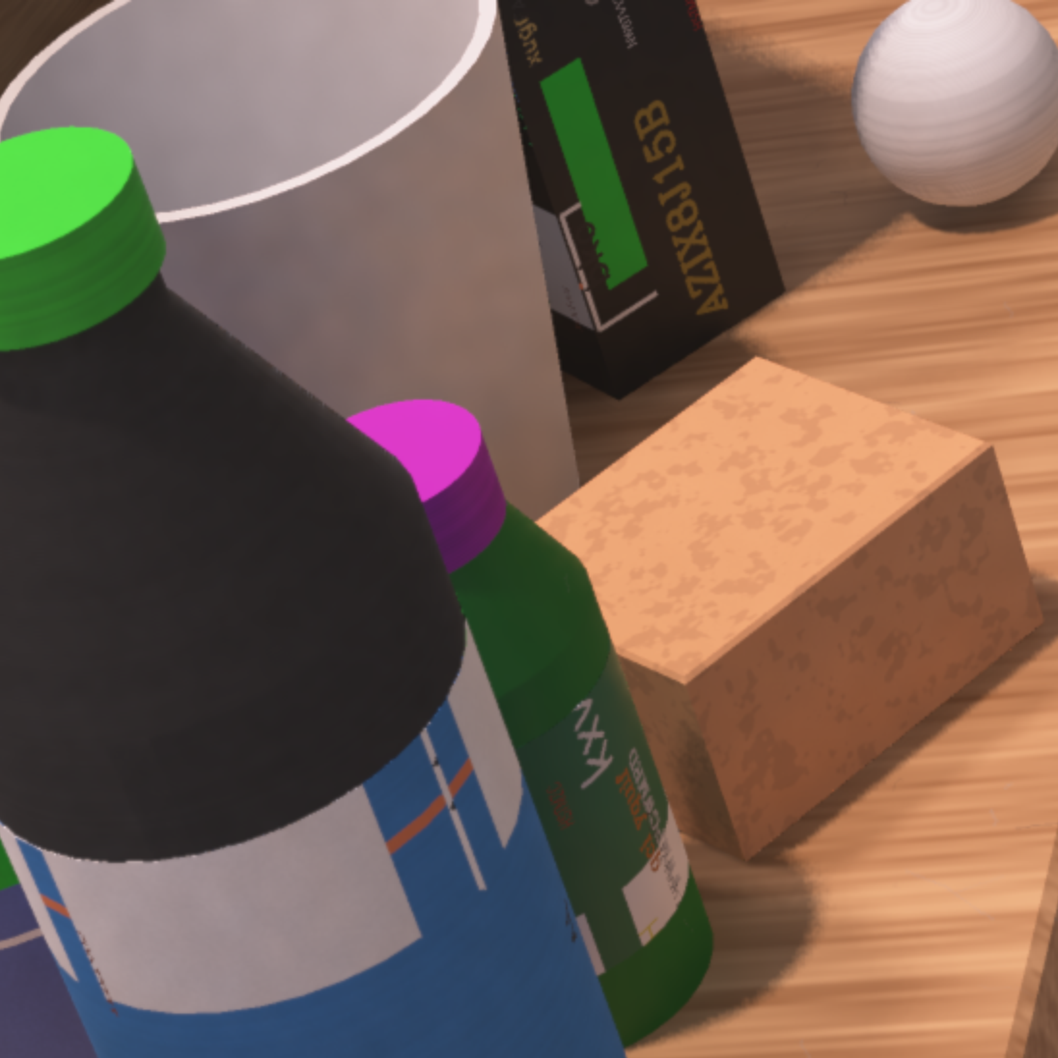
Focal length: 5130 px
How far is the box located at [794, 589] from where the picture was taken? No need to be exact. 80 cm.
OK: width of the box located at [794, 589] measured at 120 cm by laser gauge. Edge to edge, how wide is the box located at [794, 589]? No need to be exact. I think there's been a mix-up: it looks like 7 cm, not 120 cm.
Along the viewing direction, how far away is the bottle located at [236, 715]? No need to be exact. 64 cm.
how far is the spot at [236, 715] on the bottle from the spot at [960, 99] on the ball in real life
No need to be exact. 32 cm.
